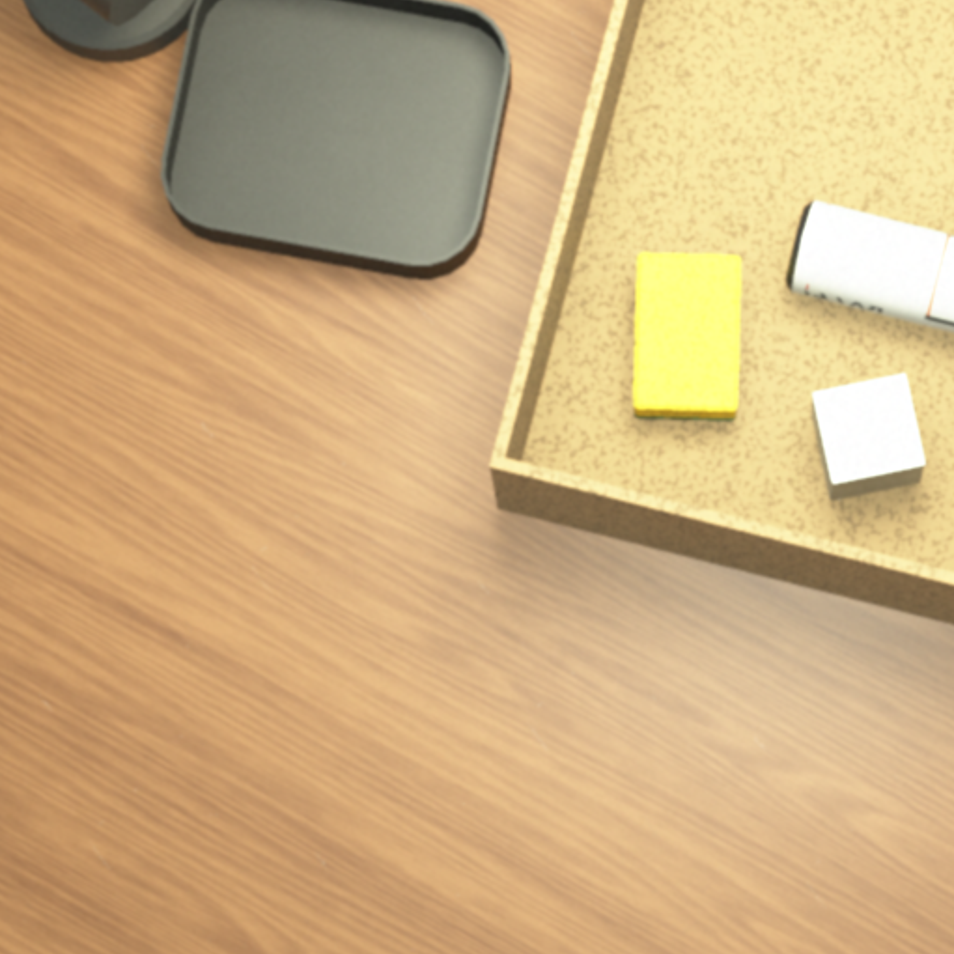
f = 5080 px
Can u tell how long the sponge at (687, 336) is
0.09 m.
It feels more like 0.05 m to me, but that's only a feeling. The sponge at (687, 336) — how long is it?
0.09 m.
